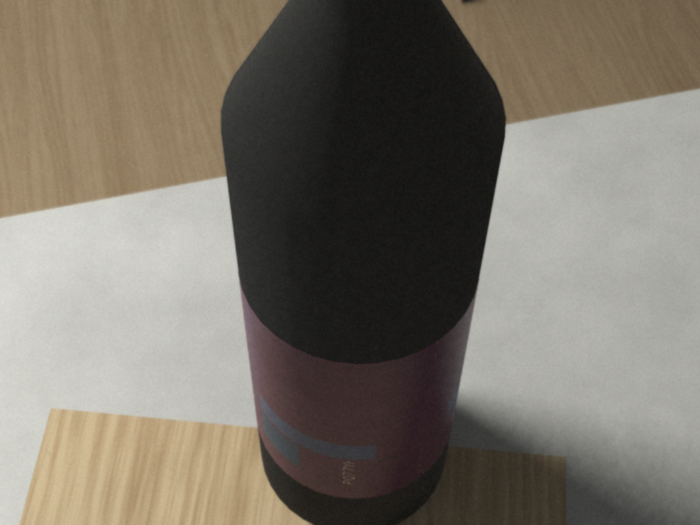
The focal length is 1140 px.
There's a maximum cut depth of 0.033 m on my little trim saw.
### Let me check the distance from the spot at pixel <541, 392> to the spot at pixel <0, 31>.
1.449 m

